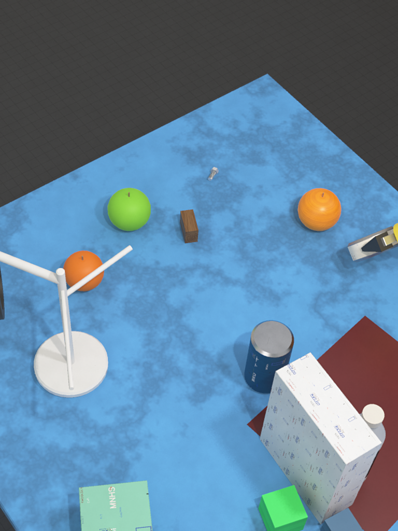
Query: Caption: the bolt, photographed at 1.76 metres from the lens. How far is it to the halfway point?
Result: 0.88 metres
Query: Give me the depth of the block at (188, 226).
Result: ~1.65 metres
